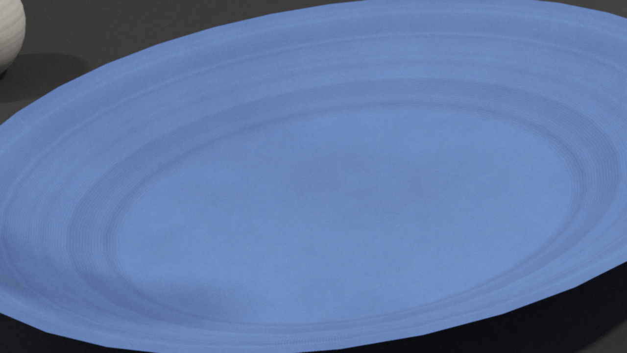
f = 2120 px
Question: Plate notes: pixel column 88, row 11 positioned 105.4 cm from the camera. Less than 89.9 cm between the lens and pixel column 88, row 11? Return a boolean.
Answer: false

